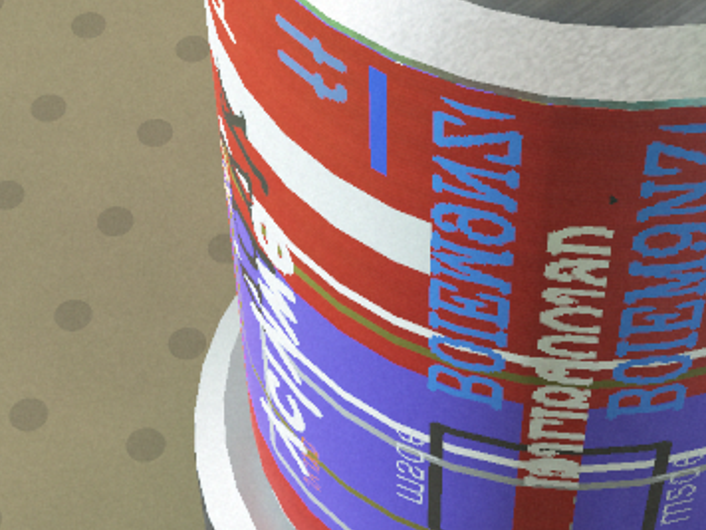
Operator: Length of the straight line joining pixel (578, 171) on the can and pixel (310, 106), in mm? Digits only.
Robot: 25
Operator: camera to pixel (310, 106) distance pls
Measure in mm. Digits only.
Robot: 187
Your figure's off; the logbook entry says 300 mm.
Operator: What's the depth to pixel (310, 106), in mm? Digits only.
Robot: 300
